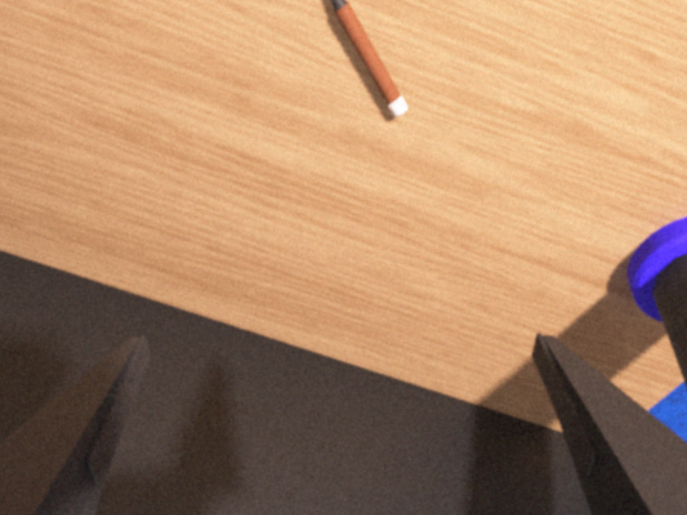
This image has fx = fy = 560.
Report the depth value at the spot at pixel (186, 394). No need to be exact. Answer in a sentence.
It's 45 cm away.
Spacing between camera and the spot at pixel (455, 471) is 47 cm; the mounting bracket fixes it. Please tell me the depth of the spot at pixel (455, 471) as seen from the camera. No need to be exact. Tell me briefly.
47 cm from the camera.
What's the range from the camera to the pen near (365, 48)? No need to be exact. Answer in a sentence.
That's 33 cm.
